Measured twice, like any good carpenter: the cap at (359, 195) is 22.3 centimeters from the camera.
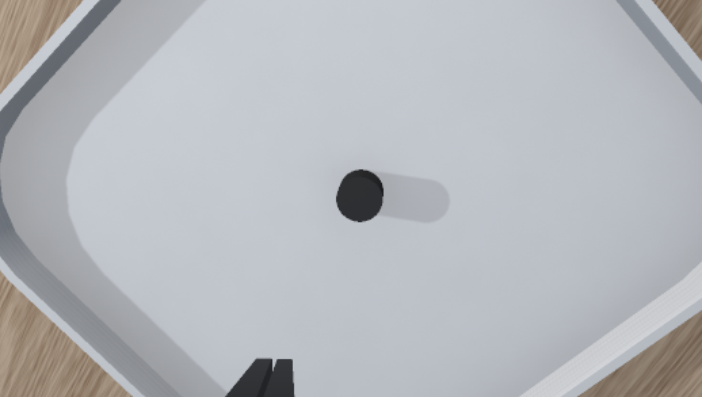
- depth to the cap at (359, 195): 22.3 centimeters
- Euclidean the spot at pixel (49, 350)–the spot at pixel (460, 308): 18.8 centimeters
